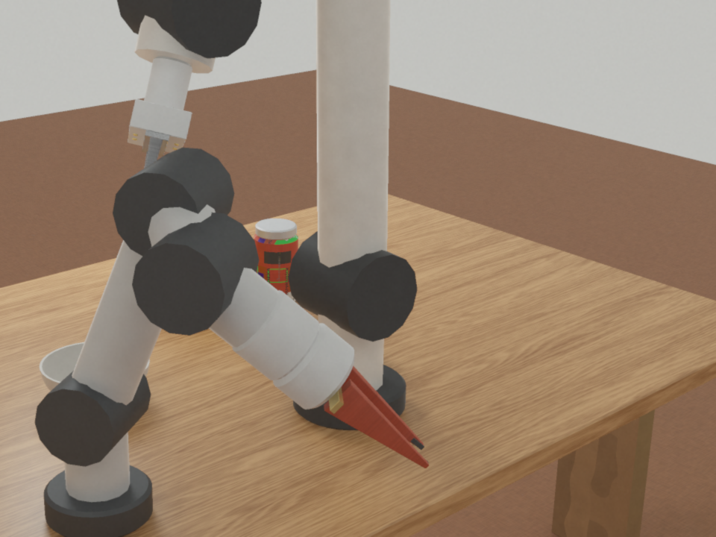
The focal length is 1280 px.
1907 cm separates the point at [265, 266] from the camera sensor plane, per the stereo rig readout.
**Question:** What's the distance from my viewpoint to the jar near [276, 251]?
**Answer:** 1895 millimeters

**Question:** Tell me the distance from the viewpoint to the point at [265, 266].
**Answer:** I think there's been a mix-up: it looks like 1907 millimeters, not 1907 cm.

